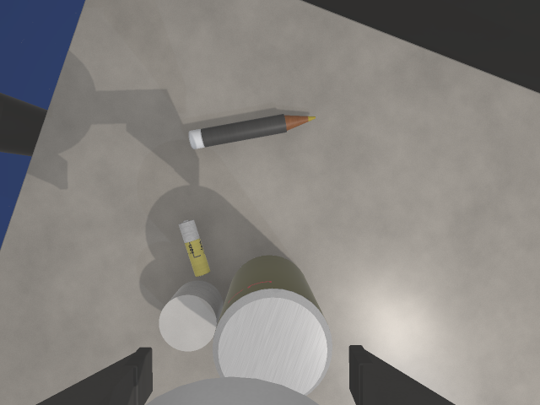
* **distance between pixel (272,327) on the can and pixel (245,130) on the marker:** 165 millimeters
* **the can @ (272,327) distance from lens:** 194 millimeters
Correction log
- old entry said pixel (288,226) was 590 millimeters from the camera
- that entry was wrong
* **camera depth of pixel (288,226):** 303 millimeters
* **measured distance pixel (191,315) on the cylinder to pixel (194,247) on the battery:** 58 millimeters
